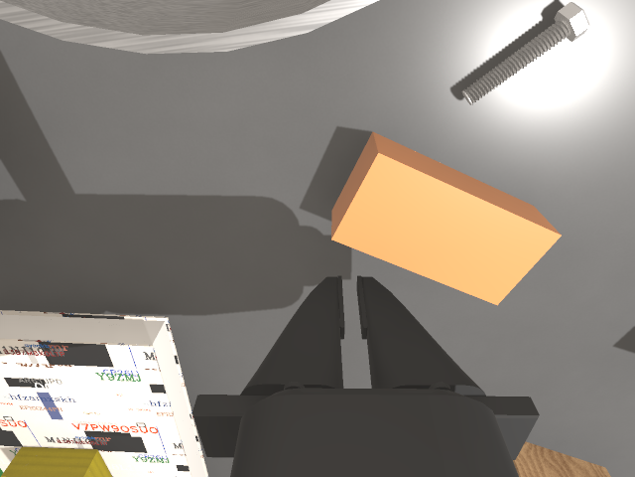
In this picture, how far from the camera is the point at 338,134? The point at 338,134 has a depth from the camera of 143 mm.
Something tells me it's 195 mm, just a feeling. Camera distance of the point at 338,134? In camera coordinates, the point at 338,134 has a depth of 143 mm.
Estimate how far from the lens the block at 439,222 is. The depth at the block at 439,222 is 134 mm.
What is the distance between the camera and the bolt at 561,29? The distance from the camera to the bolt at 561,29 is 116 mm.
